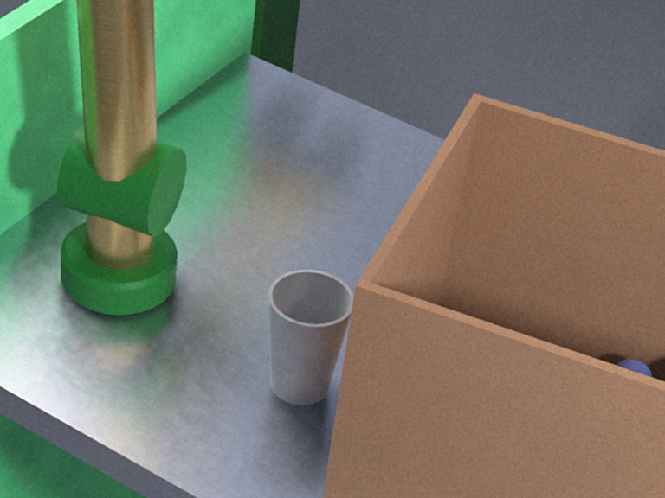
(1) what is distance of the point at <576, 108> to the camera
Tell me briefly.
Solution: Roughly 3446 mm from the viewpoint.
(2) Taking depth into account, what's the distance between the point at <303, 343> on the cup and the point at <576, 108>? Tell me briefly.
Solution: Just about 2183 mm.
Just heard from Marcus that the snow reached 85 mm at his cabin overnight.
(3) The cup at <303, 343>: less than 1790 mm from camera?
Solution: Yes.
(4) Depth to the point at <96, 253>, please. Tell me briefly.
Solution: 1444 mm.
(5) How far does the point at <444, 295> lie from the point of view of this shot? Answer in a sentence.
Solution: I'd estimate 1489 mm.
